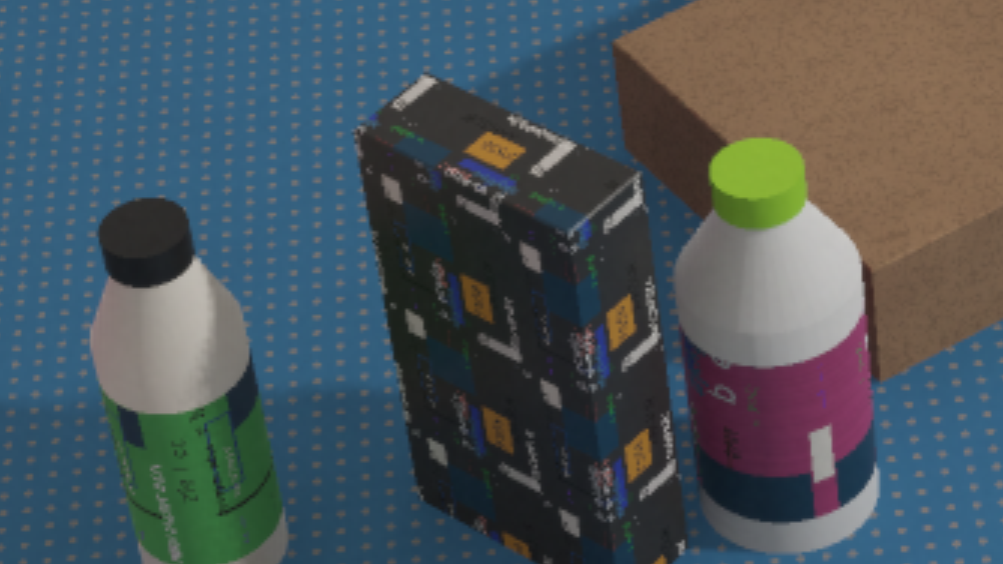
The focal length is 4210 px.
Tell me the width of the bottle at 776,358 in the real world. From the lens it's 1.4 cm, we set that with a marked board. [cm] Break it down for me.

1.4 cm can't be right, so I'll go by the picture.
Depth ~ 137.5 cm
Edges: (684, 355), (866, 336)
Apparent size = sqrt((866 - 684)**2 + (355 - 336)**2) = 183 px
Real size = depth * apparent size / focal length = 137.5 * 183 / 4210 = 6.0 cm
